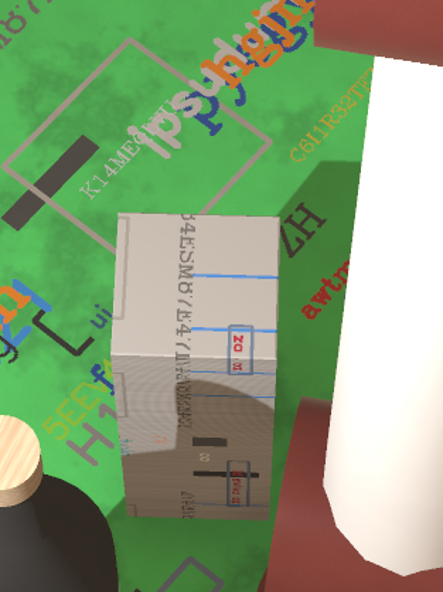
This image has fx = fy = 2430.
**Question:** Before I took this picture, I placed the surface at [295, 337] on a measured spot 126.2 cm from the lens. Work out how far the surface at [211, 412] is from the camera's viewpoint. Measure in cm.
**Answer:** 109.5 cm from the camera.

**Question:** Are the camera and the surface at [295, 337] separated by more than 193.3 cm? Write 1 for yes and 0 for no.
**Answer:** 0

